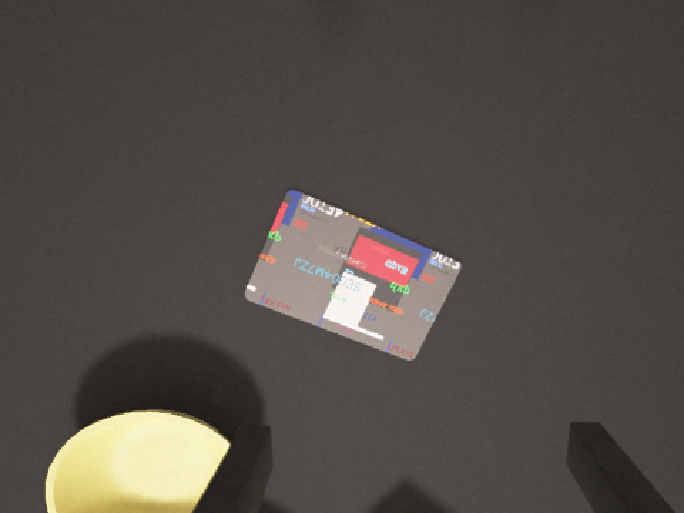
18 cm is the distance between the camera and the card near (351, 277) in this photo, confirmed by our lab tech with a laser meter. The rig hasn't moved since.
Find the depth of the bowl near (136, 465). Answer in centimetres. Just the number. 19.5
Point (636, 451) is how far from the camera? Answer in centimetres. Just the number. 20.8
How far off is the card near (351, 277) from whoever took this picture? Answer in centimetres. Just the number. 18
